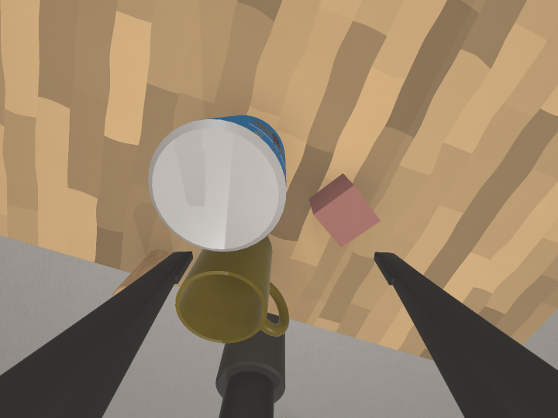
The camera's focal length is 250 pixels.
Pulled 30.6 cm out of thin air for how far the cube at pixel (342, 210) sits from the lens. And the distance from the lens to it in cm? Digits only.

20.9

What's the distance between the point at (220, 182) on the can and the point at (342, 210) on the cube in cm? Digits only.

11.6

